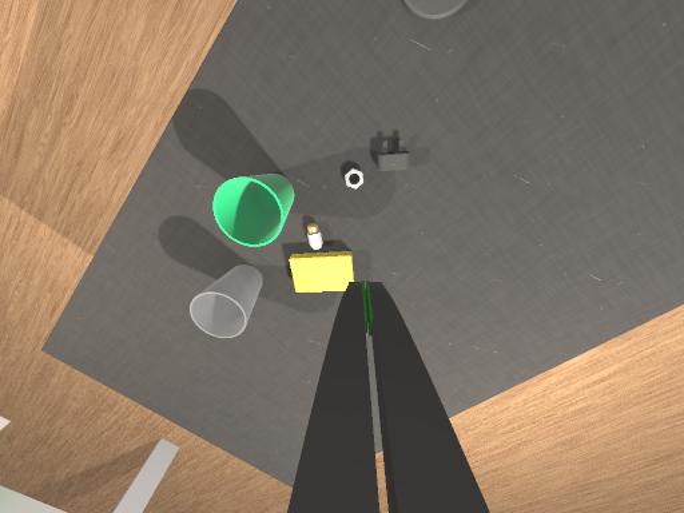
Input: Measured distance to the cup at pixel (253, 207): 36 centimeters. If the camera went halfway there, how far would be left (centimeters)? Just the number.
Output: 18
